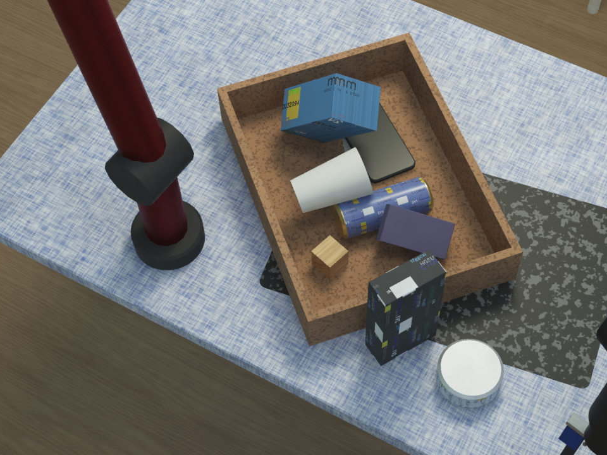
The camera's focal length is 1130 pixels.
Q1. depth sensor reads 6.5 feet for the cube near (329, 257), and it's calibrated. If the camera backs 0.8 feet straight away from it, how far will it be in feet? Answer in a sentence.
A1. It works out to 7.3 feet.

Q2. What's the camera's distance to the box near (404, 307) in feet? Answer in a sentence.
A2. The range from the camera to the box near (404, 307) is 5.8 feet.

